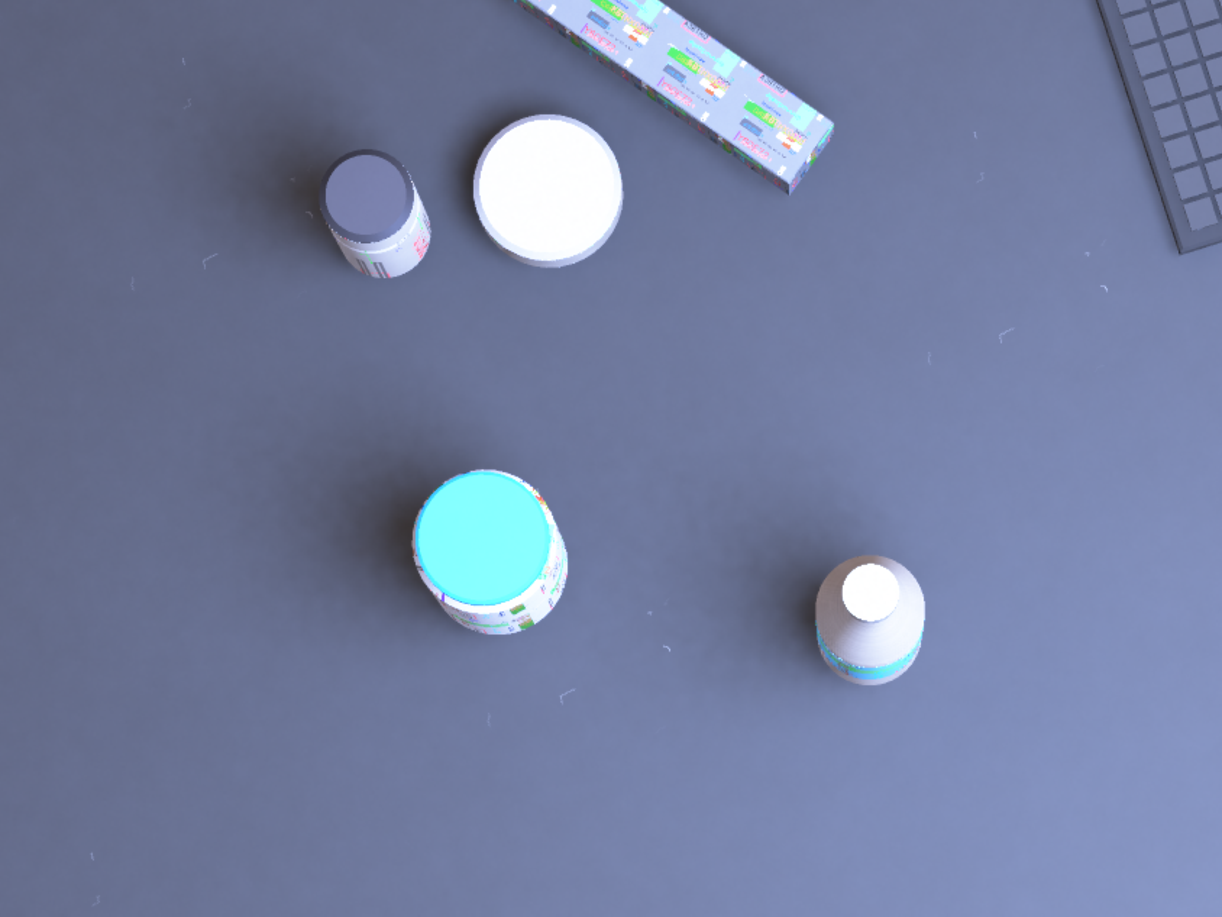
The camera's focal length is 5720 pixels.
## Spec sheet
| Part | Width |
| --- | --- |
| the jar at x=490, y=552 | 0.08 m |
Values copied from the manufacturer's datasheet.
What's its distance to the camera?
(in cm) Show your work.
Actual size = 8.0 cm (your figure)
Opposite edges: (425, 584), (554, 520)
Apparent size = √((554 − 425)² + (584 − 520)²) = 144 px
Depth = focal length × actual size ÷ apparent size = 5720 × 8.0 ÷ 144 = 317.8 cm
